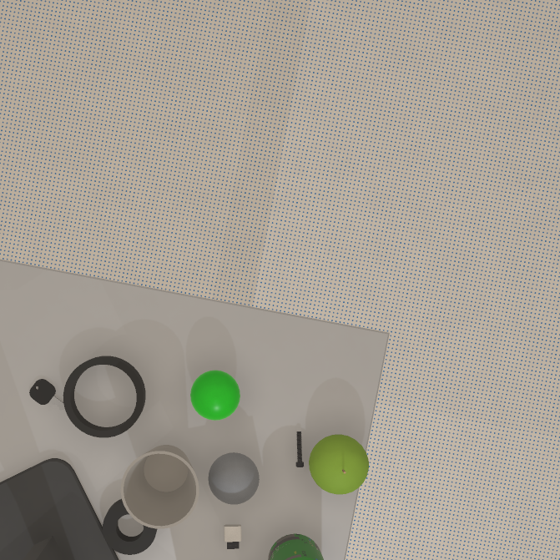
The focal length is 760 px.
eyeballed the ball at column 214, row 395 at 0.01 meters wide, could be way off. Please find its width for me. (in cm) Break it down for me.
Depth ≈ 84.6 cm
Endpoints: (197, 378), (232, 412)
Apparent span = sqrt((232 - 197)^2 + (412 - 378)^2) = 49 px
Real span = depth * apparent span / focal length = 84.6 * 49 / 760 = 5.5 cm
